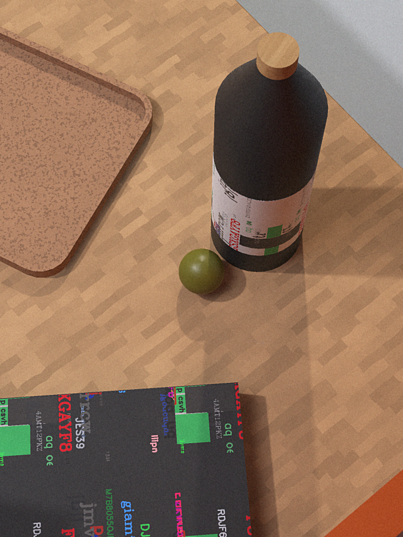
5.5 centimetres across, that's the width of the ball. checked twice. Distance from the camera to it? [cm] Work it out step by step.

Actual span = 5.5 cm (from the question)
Opposite edges: (185, 255), (217, 287)
Apparent span = √((217 - 185)² + (287 - 255)²) = 45 px
Focal length ≈ 1130 px
Distance = focal length × actual span / apparent span = 1130 × 5.5 / 45 = 138.1 cm
